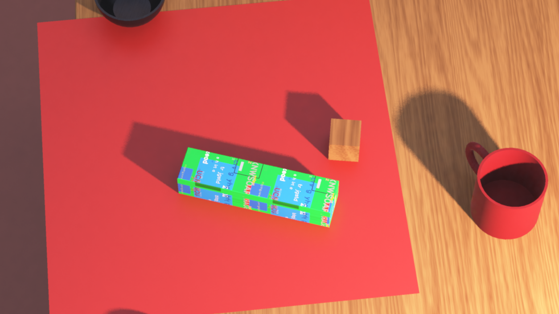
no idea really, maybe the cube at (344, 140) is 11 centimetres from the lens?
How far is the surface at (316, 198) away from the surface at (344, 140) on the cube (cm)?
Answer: 9 cm
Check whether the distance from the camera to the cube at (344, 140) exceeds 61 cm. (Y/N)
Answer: Y
